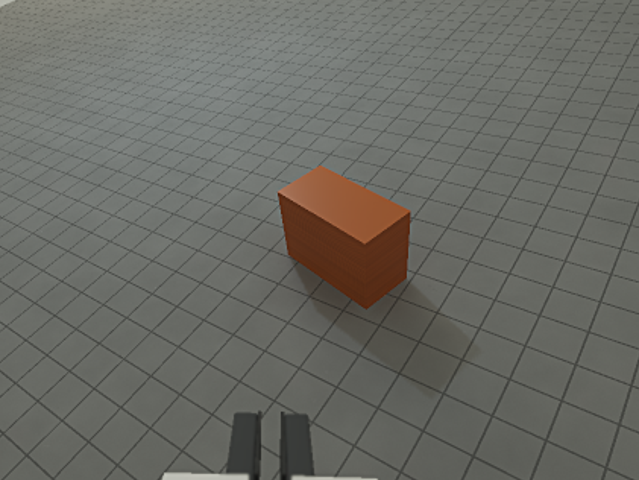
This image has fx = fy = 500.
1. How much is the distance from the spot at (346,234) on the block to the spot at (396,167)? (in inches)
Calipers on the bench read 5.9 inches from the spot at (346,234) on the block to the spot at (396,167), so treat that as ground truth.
I get 5.9 inches.
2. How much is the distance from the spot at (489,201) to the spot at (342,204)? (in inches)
Straight line: 5 inches.
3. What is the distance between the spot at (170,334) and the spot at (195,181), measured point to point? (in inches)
6.5 inches
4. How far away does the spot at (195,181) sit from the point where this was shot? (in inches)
That's 16.5 inches.
